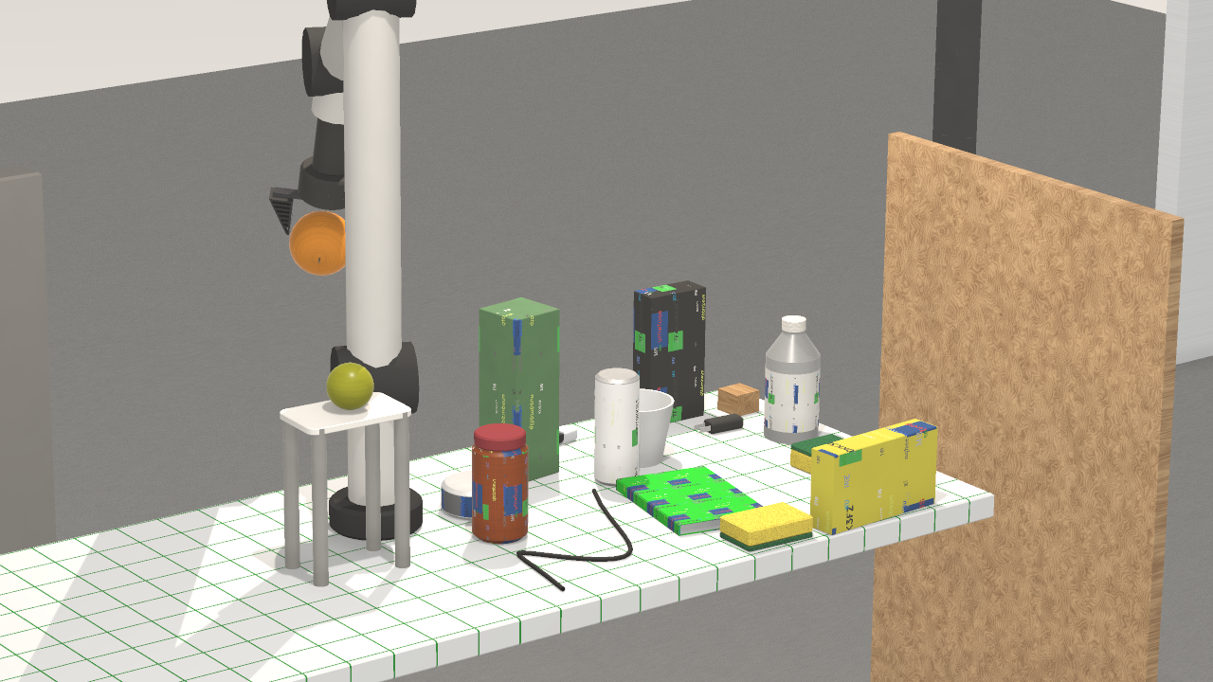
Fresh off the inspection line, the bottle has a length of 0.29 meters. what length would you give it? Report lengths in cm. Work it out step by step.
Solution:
Real size = 29.0 cm (given)
Answer: 29.0 cm
